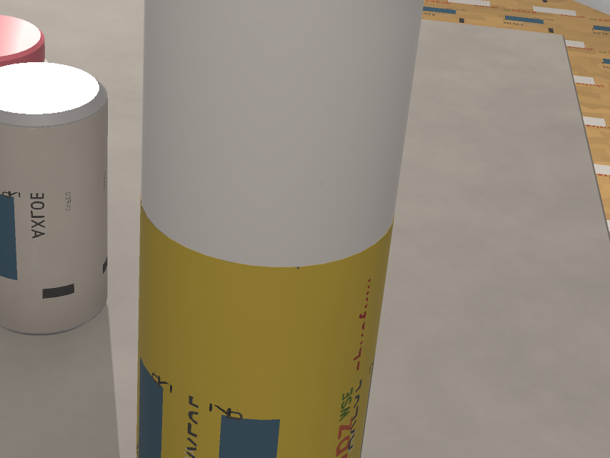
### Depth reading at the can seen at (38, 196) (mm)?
545 mm

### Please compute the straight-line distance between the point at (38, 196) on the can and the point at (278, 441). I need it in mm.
195 mm

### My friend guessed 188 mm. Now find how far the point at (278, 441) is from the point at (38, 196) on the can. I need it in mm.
195 mm

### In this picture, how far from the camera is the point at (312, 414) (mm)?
413 mm

